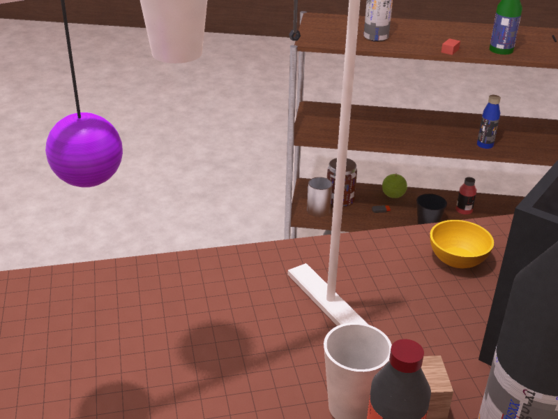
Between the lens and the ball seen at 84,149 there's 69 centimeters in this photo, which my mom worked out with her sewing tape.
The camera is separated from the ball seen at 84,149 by 69 centimeters.
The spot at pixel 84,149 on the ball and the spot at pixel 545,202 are 54.9 centimeters apart.
